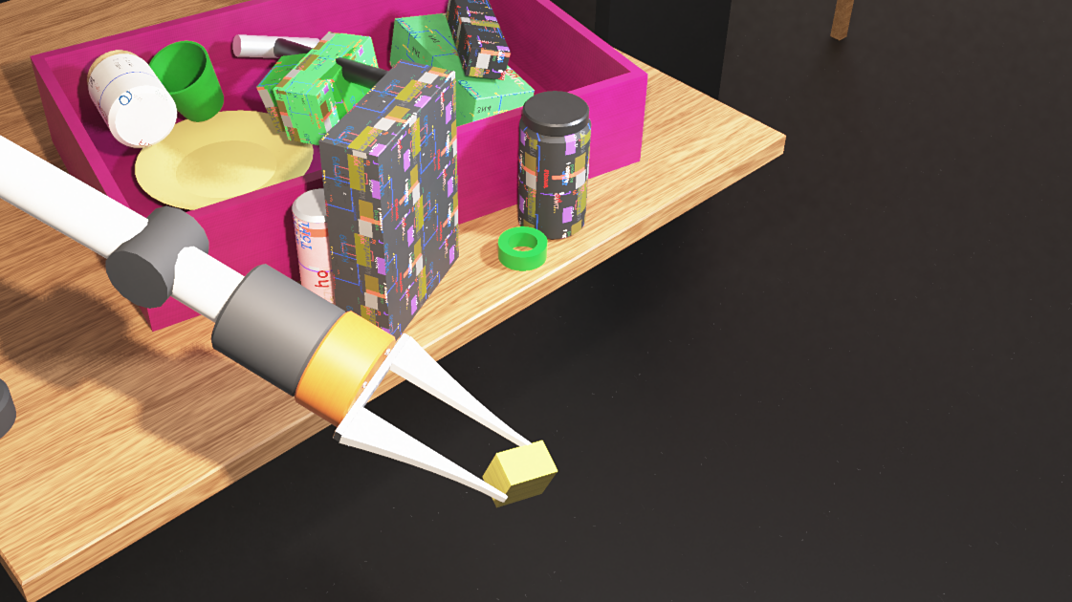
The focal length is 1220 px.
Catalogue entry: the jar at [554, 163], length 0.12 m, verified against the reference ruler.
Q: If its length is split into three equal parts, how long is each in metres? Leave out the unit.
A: 0.04
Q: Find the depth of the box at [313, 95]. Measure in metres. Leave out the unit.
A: 1
